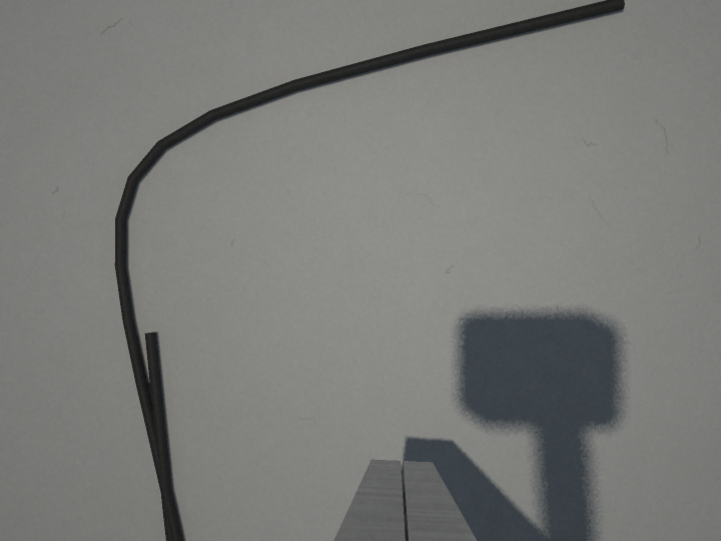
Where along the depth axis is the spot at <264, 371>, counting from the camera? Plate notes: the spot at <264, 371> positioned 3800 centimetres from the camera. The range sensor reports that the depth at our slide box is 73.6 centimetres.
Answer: 3800 centimetres can't be right. It looks like about 21.3 centimetres.
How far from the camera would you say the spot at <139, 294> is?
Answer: About 22.5 centimetres
